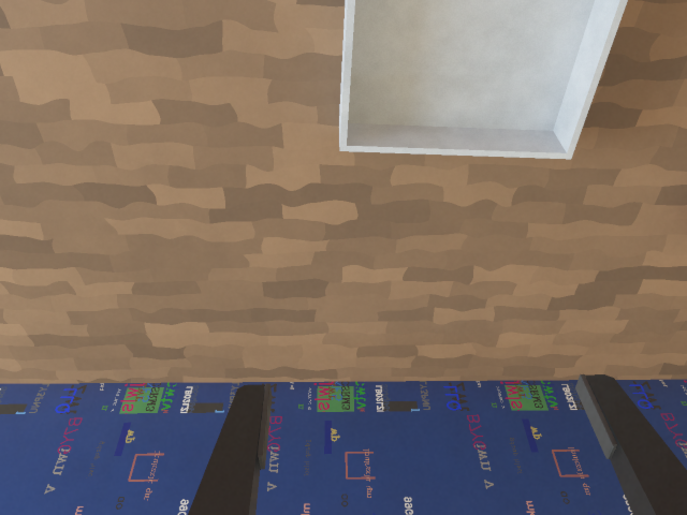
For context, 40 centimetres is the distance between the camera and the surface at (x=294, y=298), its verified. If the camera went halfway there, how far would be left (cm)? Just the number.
20
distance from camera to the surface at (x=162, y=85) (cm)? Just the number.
29.7
